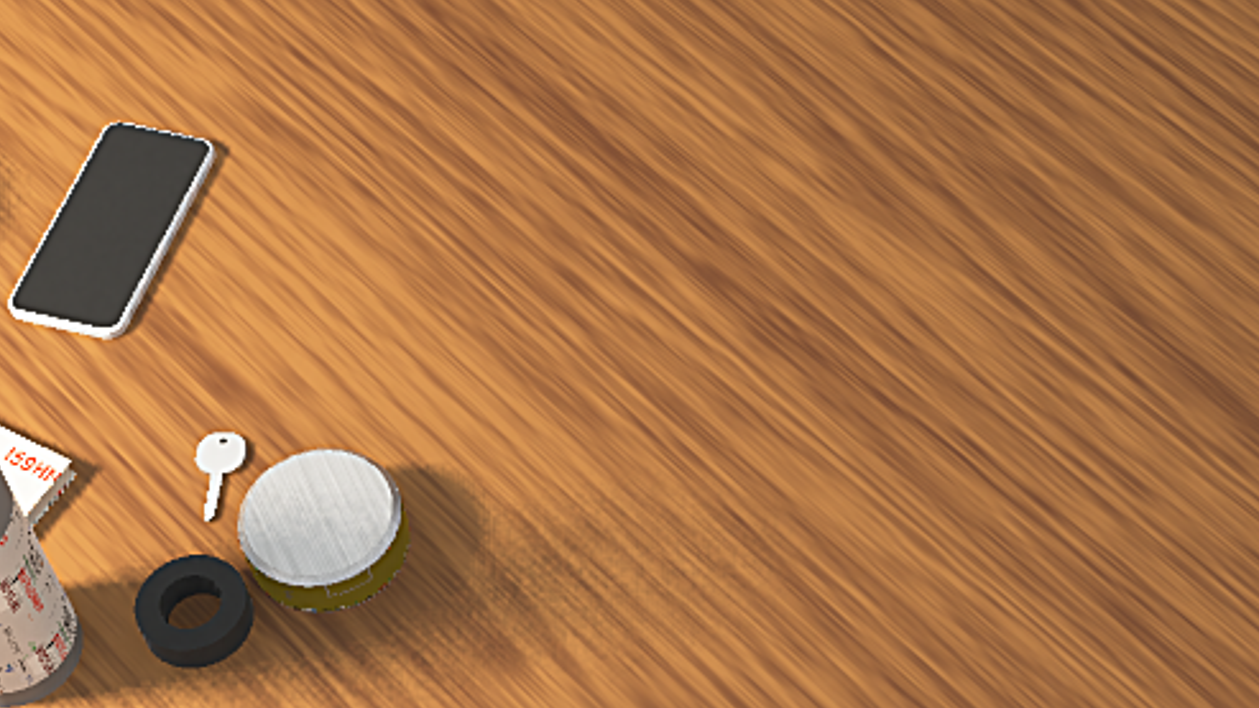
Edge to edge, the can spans 0.08 m.
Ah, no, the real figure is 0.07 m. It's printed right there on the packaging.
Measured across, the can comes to 0.07 m.
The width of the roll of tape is 0.05 m.
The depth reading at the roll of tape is 1.3 m.
